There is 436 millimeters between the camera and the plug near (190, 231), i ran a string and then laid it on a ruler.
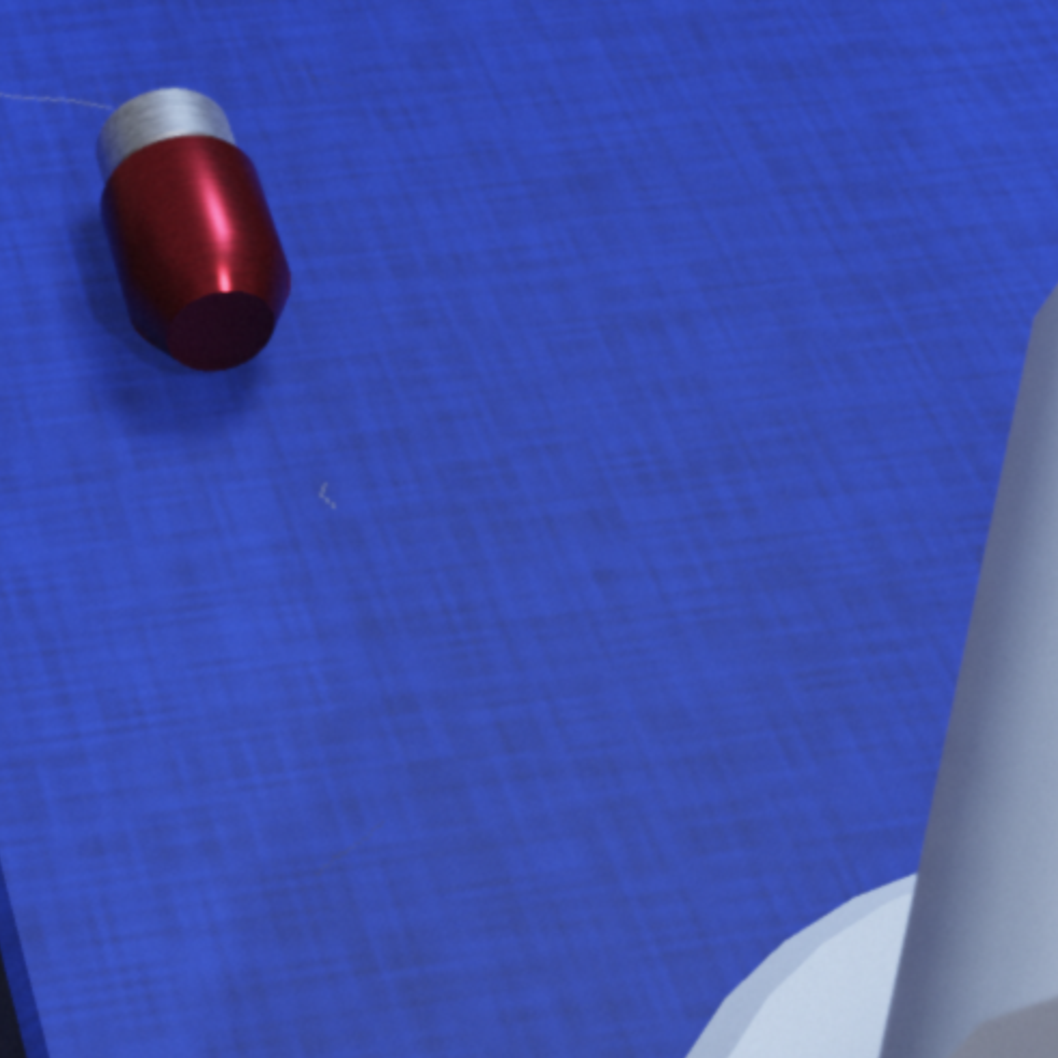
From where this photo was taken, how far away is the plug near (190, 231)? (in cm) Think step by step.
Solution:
Depth = 43.6 cm (given)
There's nothing to calculate: the depth is 43.6 cm.
